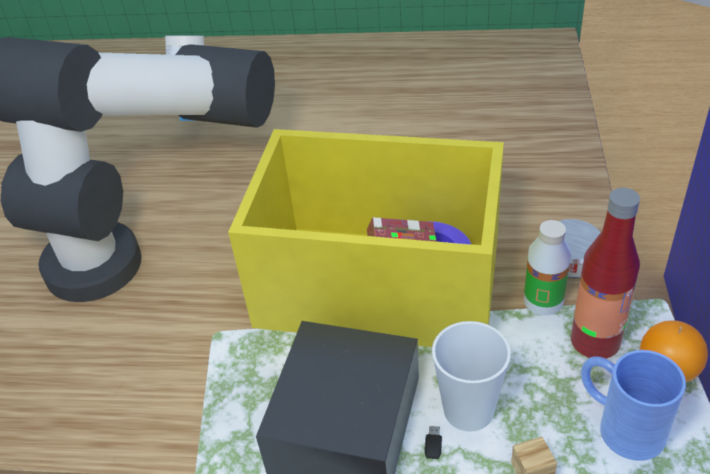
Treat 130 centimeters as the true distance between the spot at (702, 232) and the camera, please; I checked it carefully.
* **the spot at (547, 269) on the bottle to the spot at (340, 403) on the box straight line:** 23.3 centimeters.
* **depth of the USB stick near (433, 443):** 69 centimeters.
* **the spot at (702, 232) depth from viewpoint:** 130 centimeters.
